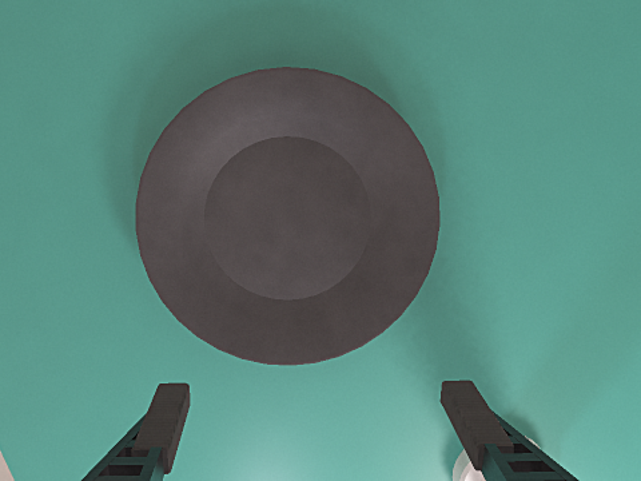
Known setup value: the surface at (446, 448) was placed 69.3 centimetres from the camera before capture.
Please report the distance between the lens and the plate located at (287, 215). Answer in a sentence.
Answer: The depth is 59.6 centimetres.
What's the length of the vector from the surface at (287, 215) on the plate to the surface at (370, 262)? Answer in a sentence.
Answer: I get 11.1 centimetres.
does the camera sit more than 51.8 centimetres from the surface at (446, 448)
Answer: yes
